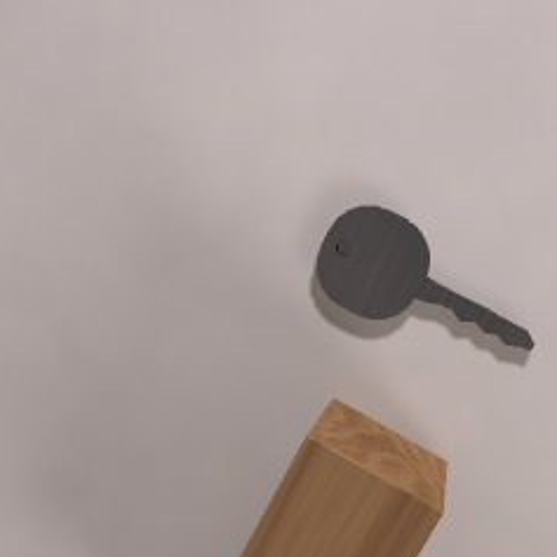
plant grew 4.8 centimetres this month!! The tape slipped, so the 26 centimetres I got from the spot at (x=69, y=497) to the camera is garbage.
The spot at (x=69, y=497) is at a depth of 22.3 centimetres.
